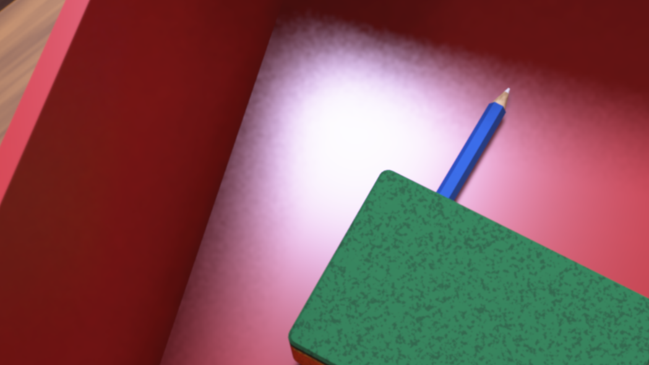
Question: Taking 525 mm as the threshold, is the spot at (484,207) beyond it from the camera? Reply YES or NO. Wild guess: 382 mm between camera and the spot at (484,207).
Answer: NO

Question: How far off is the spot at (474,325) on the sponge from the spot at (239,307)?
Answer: 90 mm

